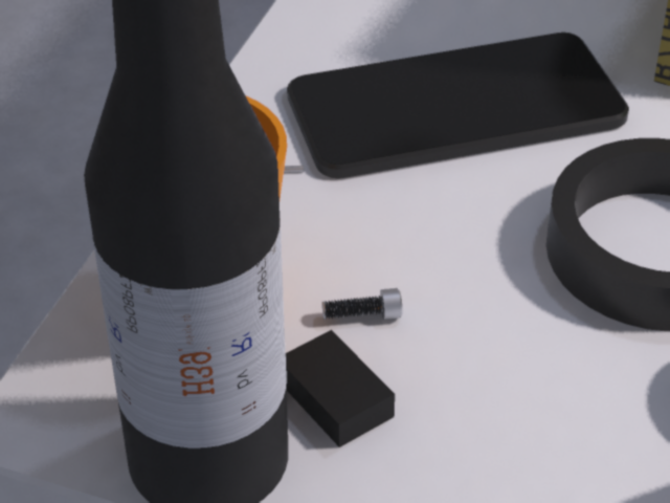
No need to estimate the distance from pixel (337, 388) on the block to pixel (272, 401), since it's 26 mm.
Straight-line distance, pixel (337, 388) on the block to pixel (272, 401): 26 mm.
